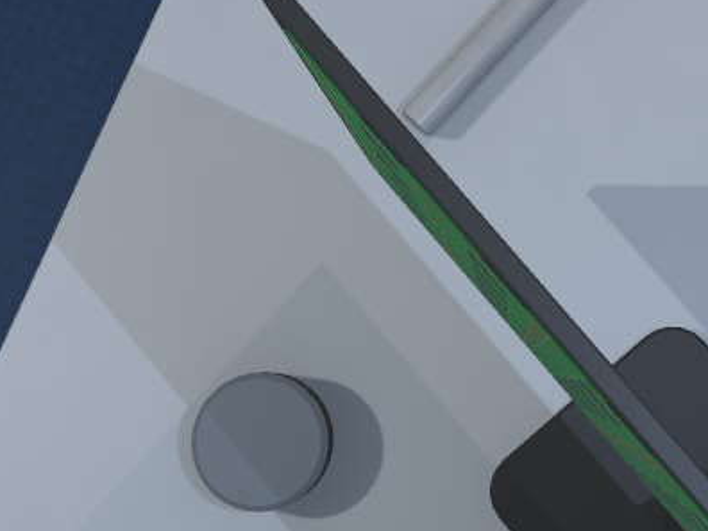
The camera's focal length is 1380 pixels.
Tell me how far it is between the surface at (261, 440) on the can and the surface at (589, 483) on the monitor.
~0.205 meters
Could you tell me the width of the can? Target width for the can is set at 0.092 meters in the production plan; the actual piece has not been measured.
~0.087 meters
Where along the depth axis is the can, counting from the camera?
~0.849 meters
